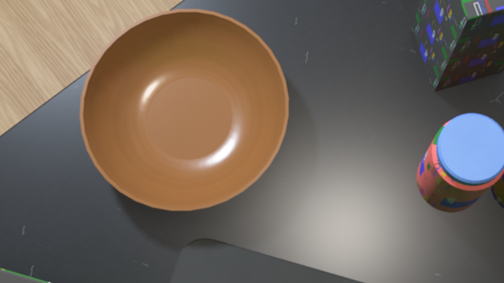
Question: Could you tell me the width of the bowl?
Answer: 18.8 centimeters

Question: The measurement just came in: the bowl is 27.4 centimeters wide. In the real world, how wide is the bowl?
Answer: 27.4 centimeters

